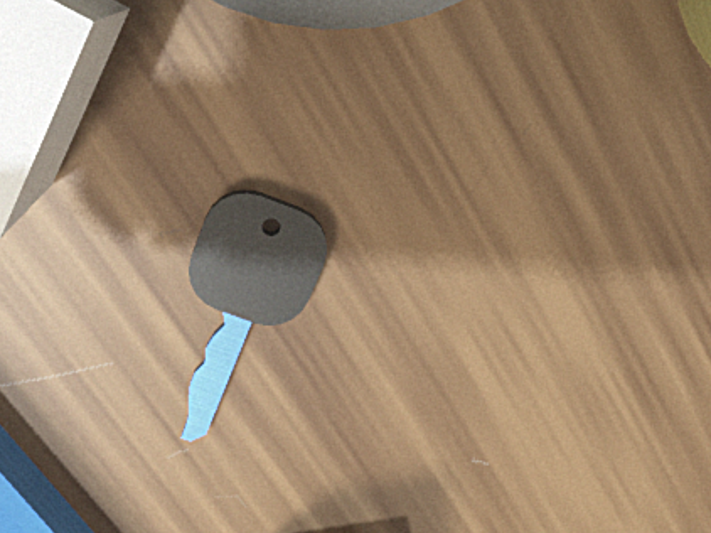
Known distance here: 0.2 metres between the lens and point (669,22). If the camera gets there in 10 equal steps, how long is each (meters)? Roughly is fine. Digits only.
0.02
